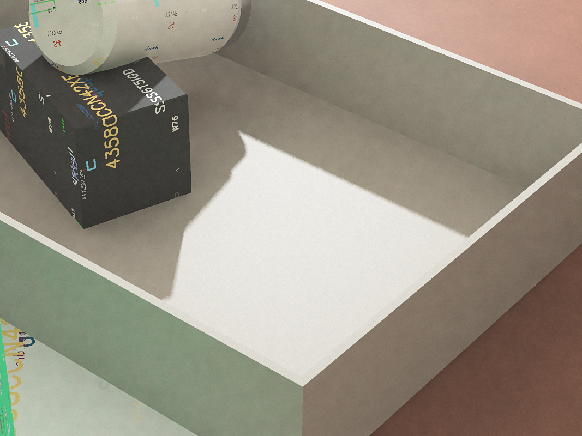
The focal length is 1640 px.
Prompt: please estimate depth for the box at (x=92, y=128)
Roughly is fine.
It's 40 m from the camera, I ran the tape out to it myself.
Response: About 0.96 m, going by the photo. Is 40 m a typo?

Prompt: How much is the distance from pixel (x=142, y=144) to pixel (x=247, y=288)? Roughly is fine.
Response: approx. 0.11 m

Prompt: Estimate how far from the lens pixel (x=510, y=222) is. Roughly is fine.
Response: approx. 0.9 m

